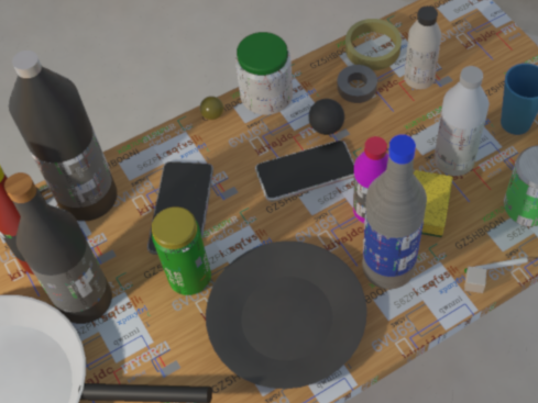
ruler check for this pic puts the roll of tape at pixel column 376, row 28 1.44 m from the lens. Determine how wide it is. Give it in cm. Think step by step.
Depth ≈ 144.0 cm, as given
Endpoints: (346, 44), (401, 44)
Size in pixels = 401 - 346 = 55 px
Focal length ≈ 880 px
Actual size = depth · size in pixels / focal length = 144.0 · 55 / 880 = 9.0 cm
